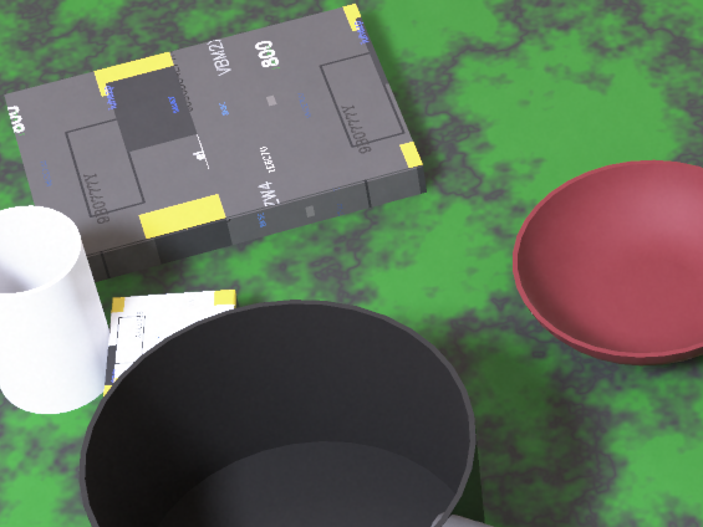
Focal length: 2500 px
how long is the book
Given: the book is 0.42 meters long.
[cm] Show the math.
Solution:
Real span ≈ 42.0 cm (your figure)
There's nothing to calculate: the length is 42.0 cm.
